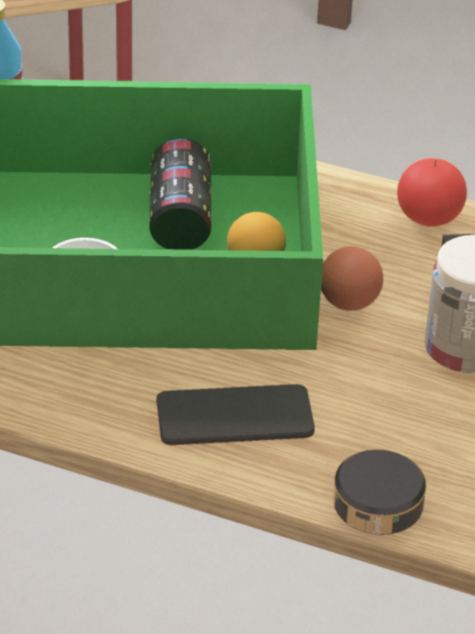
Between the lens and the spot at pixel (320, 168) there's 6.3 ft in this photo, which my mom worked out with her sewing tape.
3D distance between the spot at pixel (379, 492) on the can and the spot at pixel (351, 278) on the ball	0.8 ft
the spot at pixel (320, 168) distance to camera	6.3 ft
